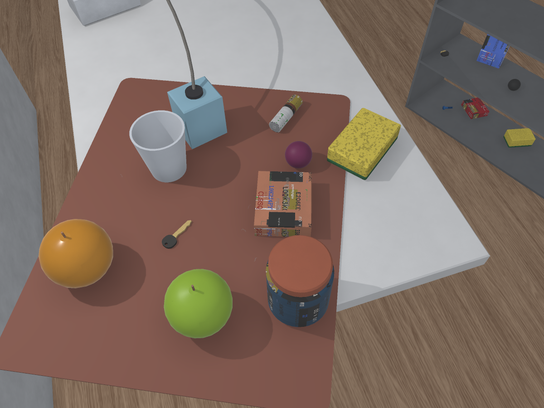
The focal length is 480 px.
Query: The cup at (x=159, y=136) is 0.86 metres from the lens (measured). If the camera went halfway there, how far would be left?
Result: That would be 0.43 metres.
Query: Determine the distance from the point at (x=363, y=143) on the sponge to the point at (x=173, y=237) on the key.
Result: Straight line: 0.37 metres.
